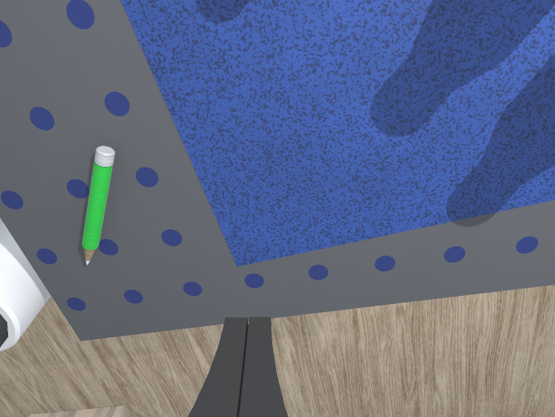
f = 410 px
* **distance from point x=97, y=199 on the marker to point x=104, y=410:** 2153 millimeters
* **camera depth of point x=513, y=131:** 268 millimeters
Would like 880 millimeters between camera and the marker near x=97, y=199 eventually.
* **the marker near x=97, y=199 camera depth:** 295 millimeters
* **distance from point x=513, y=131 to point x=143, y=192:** 263 millimeters
